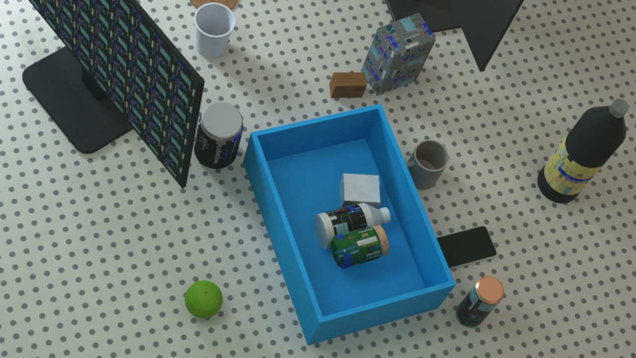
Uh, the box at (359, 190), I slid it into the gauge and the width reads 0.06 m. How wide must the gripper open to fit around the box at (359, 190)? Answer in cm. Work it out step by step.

True span = 6.0 cm (given)
There's nothing to calculate: the width is 6.0 cm.
